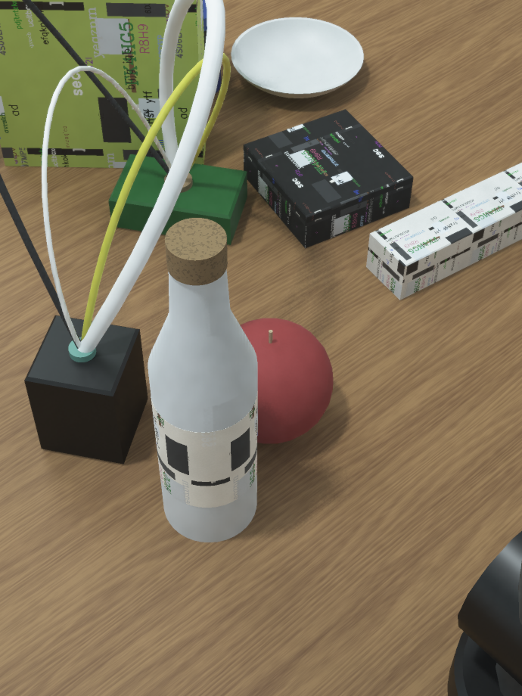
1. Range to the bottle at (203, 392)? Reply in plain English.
Measured from the camera, the bottle at (203, 392) is 570 millimetres away.
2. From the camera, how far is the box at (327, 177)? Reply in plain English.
The camera sees the box at (327, 177) at a depth of 857 millimetres.
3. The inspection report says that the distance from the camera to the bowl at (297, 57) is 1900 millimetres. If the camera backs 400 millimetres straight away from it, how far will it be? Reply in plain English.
Going by the figure you gave, it's 2300 millimetres.
